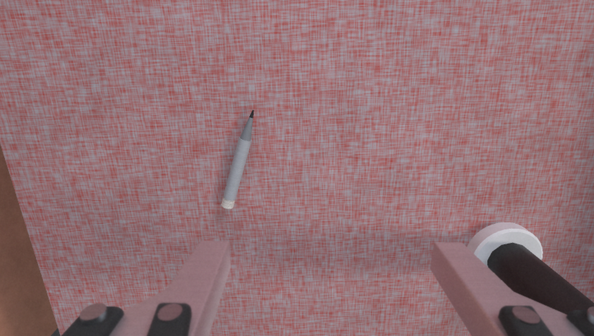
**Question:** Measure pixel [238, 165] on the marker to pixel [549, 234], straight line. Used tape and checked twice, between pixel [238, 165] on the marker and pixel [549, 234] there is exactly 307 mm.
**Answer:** 307 mm

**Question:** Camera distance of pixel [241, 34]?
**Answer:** 265 mm

